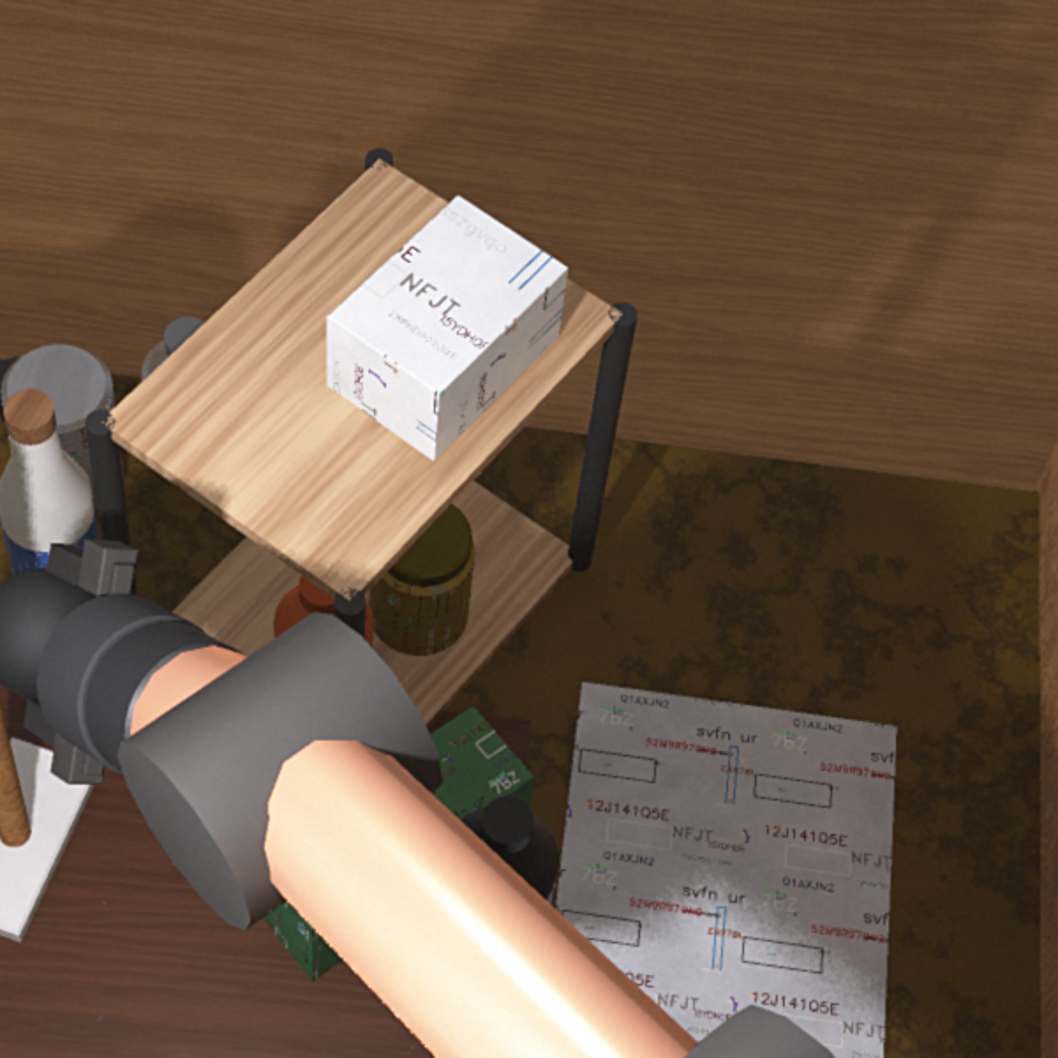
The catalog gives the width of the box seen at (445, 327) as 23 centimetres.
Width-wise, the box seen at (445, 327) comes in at 23 centimetres.
